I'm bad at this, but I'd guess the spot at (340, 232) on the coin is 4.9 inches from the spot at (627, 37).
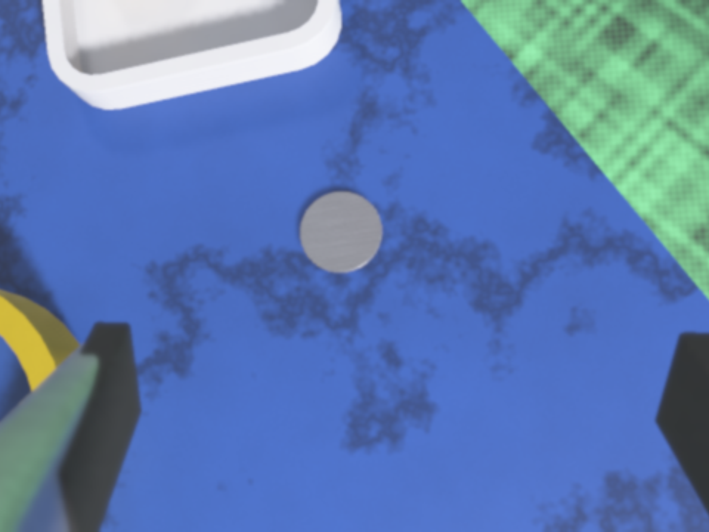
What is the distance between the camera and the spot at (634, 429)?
8.4 inches
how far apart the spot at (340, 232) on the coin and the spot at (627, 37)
4.2 inches
